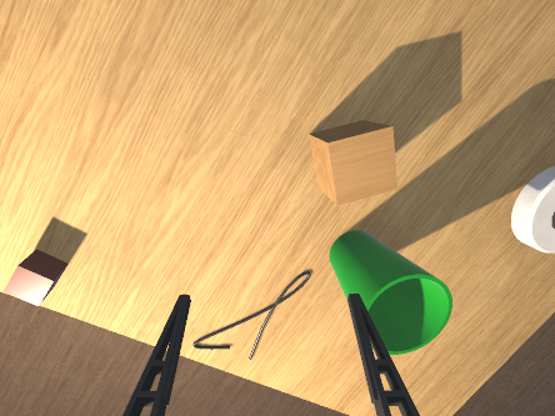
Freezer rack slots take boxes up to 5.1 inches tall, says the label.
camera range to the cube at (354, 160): 9 inches
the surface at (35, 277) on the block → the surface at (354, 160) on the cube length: 10.1 inches
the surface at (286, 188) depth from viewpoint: 10.9 inches
